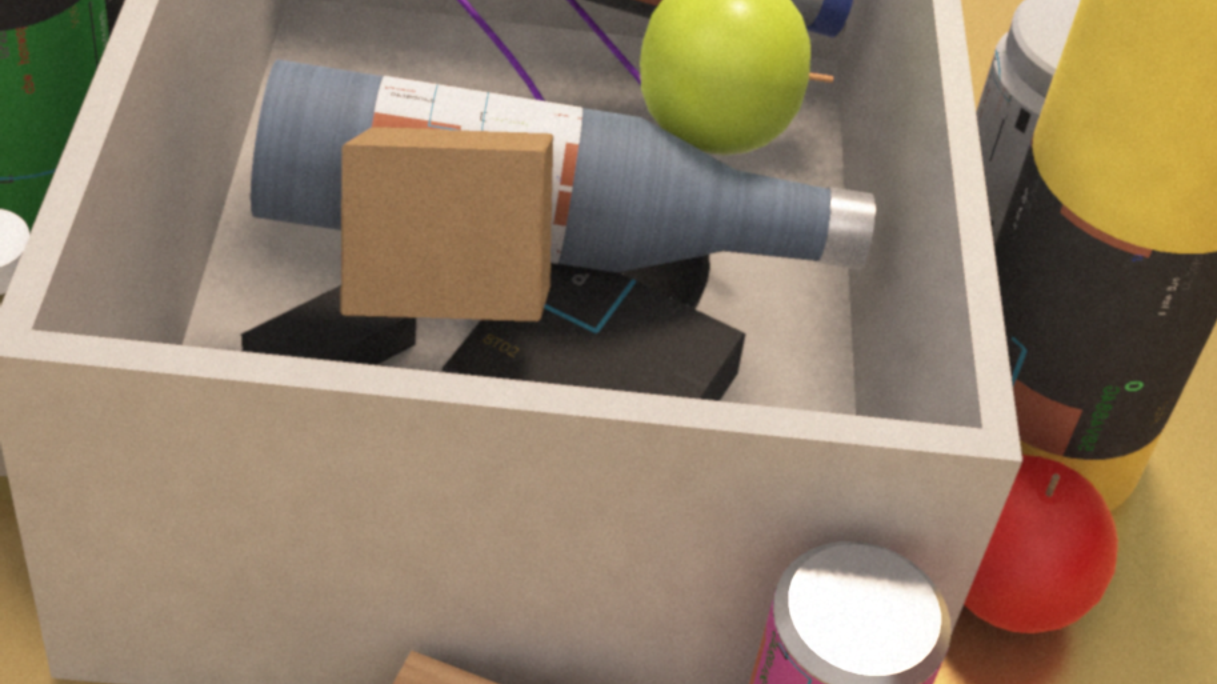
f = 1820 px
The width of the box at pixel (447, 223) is 6.9 centimetres.
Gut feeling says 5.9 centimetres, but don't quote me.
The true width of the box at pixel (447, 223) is 6.9 centimetres.
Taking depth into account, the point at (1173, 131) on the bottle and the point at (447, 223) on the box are 24 centimetres apart.
